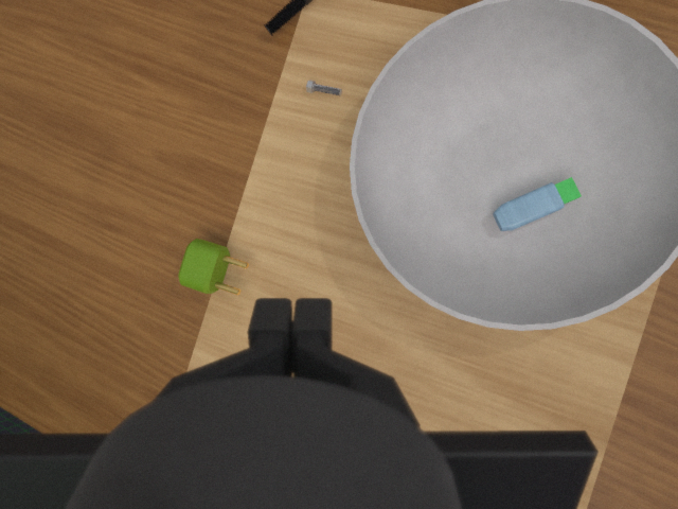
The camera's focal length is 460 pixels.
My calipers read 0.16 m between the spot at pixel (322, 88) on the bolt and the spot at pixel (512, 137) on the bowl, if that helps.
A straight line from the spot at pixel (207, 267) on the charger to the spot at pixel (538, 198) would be 0.261 m long.
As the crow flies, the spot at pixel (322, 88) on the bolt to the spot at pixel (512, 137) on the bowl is 0.16 m.
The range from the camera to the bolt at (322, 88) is 0.392 m.
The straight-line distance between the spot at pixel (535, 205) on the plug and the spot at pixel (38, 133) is 0.466 m.
